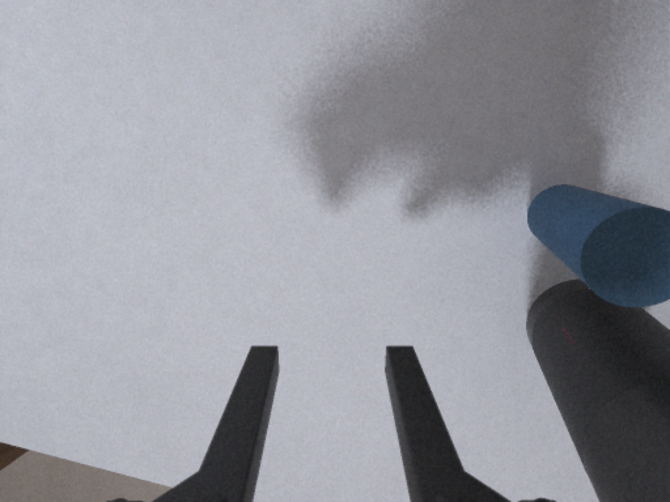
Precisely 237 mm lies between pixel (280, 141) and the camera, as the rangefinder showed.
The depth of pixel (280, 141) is 237 mm.
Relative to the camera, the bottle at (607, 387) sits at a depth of 130 mm.
